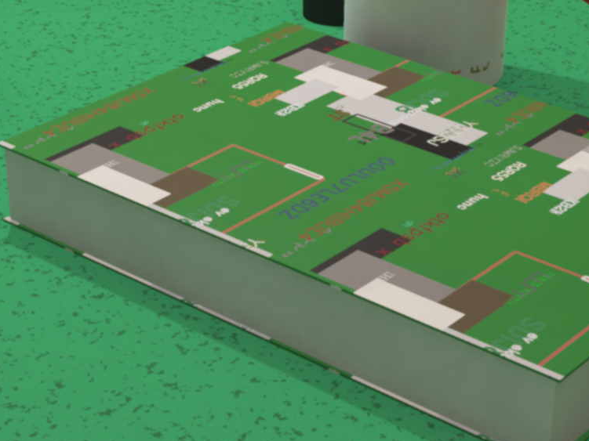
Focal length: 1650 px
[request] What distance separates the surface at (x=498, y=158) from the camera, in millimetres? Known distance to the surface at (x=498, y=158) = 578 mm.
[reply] 578 mm
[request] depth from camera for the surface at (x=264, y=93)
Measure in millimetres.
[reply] 626 mm
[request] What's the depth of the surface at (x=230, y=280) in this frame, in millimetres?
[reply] 532 mm
